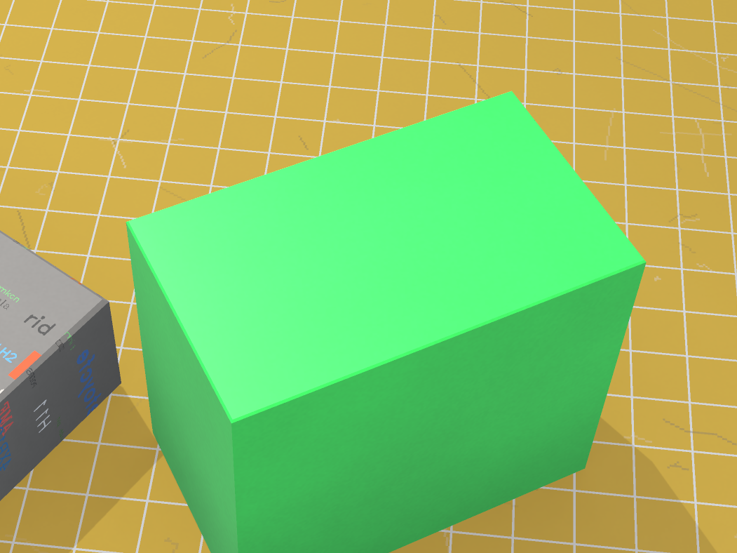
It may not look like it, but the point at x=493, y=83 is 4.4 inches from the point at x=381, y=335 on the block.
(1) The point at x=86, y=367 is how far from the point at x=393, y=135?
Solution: 2.4 inches
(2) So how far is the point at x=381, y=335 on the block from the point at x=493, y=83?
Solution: 4.4 inches
